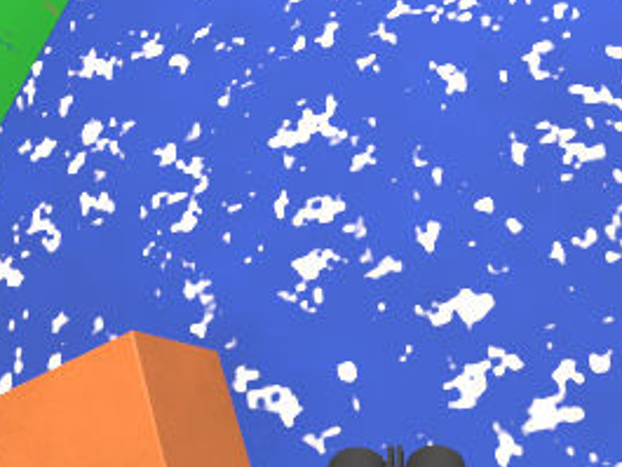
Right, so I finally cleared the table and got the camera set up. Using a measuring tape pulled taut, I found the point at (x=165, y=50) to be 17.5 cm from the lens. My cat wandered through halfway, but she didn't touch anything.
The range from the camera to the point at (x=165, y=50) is 17.5 cm.
